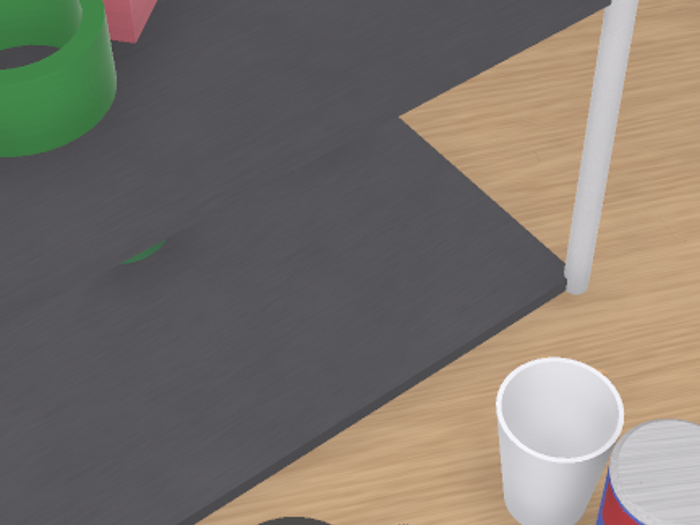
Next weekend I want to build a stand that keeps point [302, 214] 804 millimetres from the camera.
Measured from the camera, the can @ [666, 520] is 744 millimetres away.
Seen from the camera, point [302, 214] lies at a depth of 1025 millimetres.
